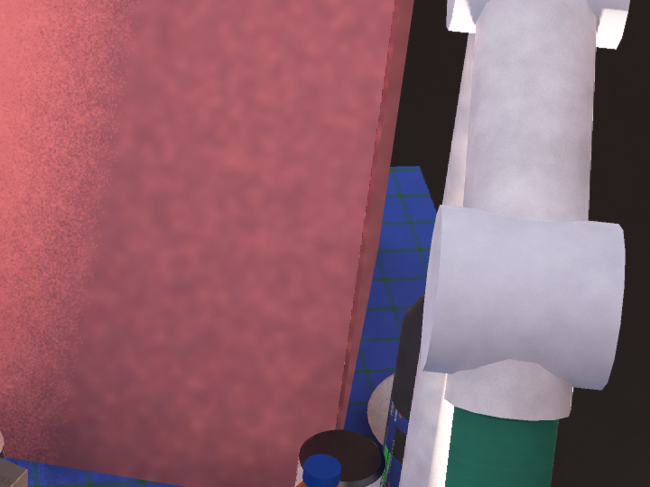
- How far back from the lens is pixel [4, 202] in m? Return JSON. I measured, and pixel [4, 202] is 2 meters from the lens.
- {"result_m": 2}
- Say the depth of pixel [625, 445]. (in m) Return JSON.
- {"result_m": 3.28}
